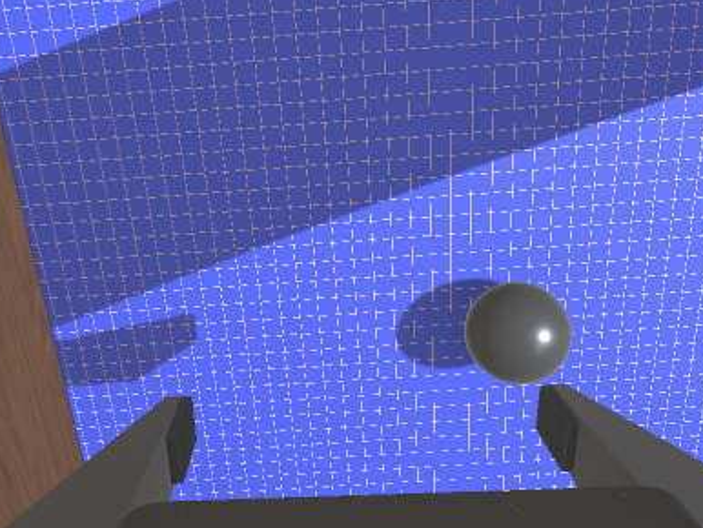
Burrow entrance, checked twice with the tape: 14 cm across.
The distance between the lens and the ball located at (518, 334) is 21 cm.
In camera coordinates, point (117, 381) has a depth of 26 cm.
